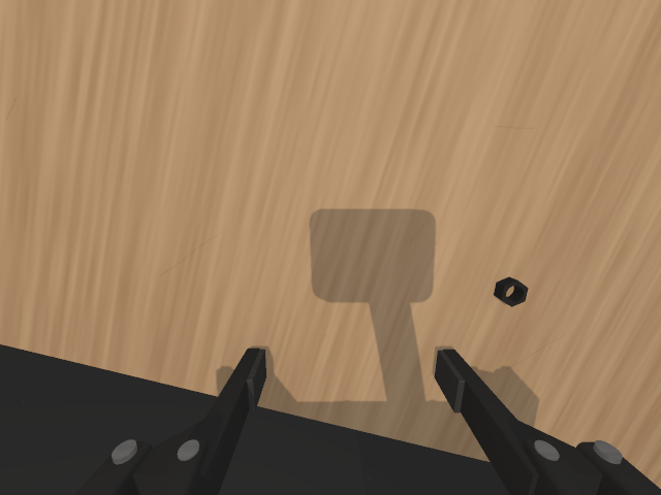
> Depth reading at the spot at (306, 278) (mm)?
Depth: 99 millimeters.
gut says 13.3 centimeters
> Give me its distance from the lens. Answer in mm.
Depth: 99 millimeters.
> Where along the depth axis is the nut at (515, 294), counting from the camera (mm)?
100 millimeters or so.
